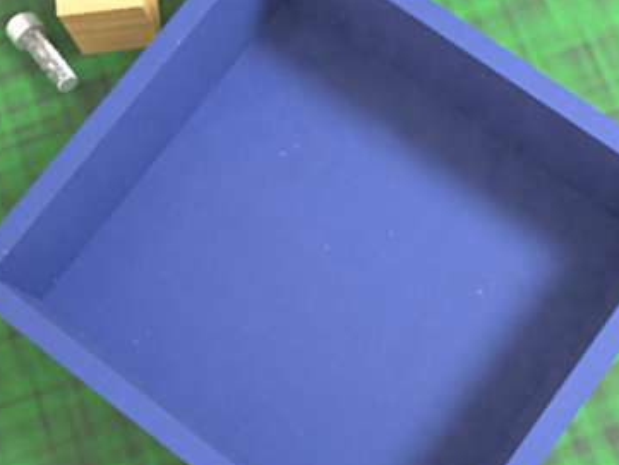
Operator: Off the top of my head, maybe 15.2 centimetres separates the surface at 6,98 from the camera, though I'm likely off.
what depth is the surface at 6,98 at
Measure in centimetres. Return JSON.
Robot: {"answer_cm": 33}
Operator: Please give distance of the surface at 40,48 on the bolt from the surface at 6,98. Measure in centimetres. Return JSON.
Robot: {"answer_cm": 2.3}
